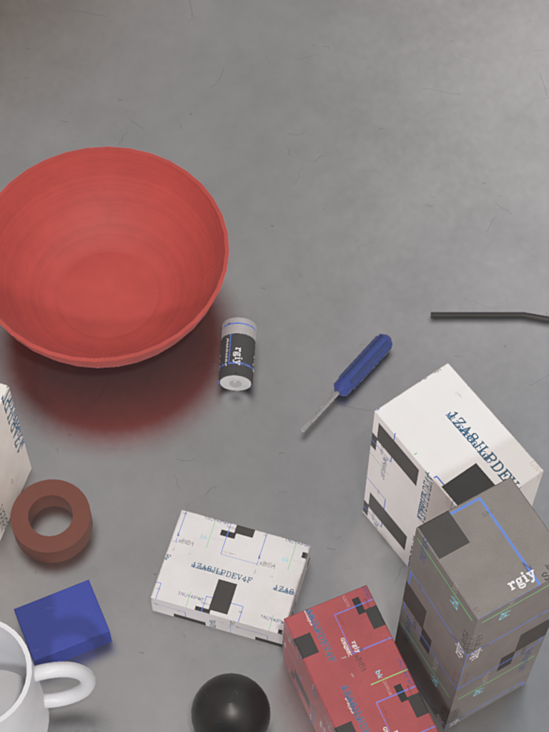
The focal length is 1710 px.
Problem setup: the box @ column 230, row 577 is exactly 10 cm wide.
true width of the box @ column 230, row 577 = 10 cm
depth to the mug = 113 cm
